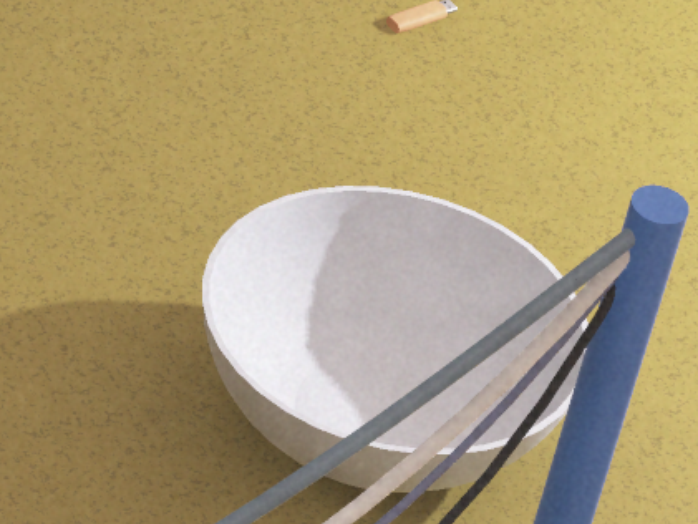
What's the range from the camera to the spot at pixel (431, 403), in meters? The spot at pixel (431, 403) sits about 2.01 m away.
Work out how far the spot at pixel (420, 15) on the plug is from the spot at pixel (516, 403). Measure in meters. roughly 0.27 m
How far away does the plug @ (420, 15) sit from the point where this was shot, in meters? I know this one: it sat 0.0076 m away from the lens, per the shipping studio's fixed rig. About 2.21 m, going by the photo. Is 0.0076 m a typo?
